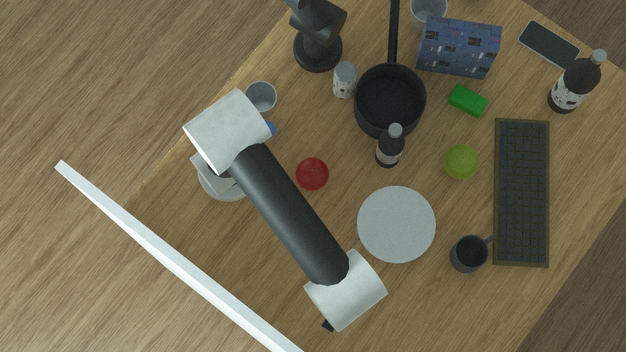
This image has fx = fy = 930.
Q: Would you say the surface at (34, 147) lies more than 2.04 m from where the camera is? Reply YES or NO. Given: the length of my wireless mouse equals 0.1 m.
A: YES.
